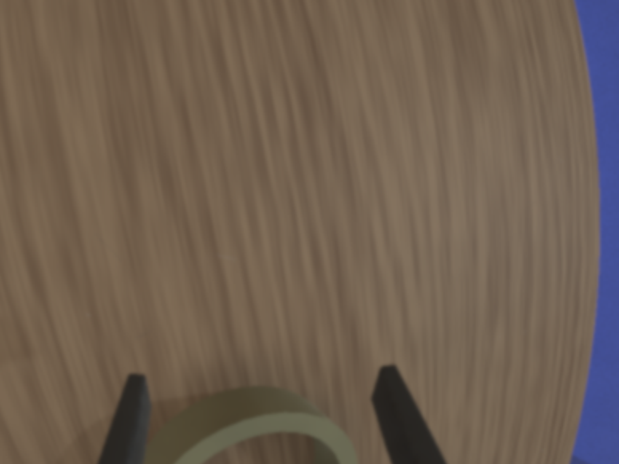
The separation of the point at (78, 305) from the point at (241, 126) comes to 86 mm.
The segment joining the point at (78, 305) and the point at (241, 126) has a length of 86 mm.
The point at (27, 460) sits 140 mm from the camera.
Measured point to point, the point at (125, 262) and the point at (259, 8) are 106 mm apart.
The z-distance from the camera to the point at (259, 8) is 163 mm.
